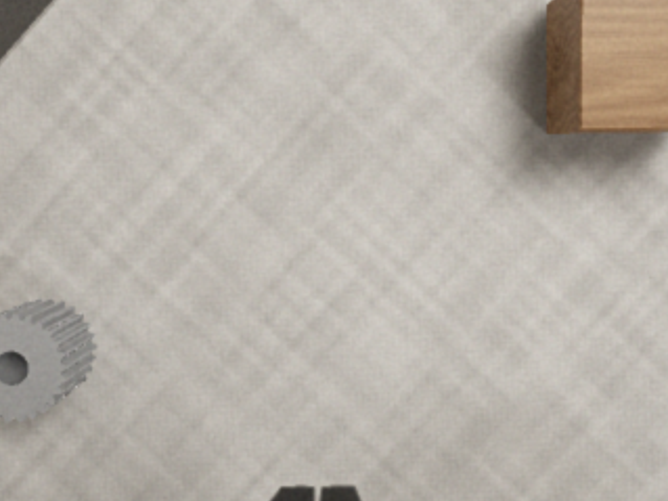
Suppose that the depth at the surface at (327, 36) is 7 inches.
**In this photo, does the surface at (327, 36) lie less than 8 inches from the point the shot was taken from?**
yes

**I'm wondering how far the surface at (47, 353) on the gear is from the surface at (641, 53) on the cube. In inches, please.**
6 inches

